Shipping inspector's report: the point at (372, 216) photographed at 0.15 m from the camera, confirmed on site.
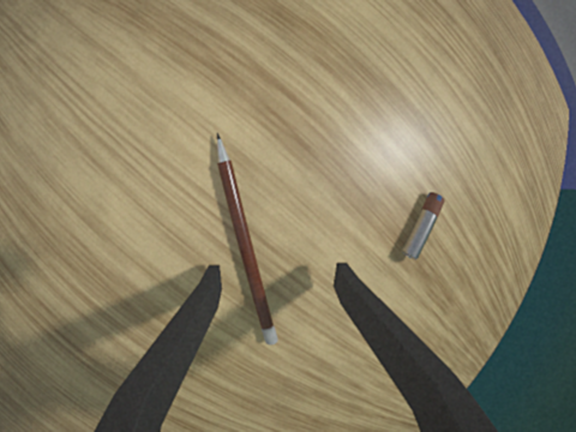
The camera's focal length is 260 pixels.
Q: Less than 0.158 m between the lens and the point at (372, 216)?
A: Yes.
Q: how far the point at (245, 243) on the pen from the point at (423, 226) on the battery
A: Approximately 0.107 m.
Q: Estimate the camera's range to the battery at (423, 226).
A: Approximately 0.148 m.
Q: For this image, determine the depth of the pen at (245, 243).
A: Approximately 0.125 m.
